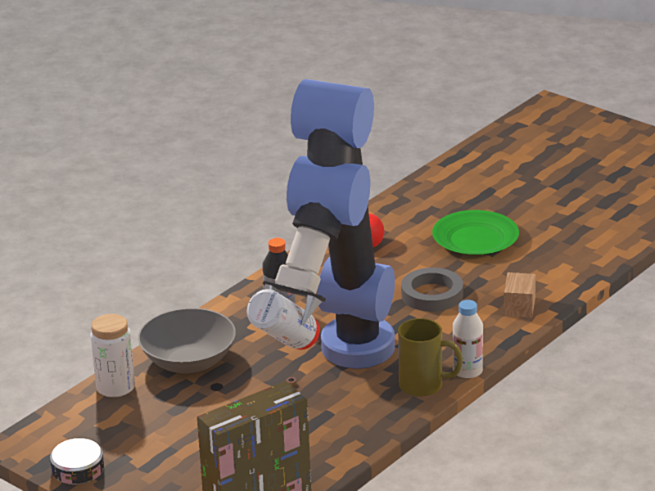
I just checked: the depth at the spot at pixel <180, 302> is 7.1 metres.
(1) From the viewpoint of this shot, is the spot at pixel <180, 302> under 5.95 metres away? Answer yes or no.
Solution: no
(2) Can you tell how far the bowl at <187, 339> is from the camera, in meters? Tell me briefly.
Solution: In camera coordinates, the bowl at <187, 339> has a depth of 4.93 metres.
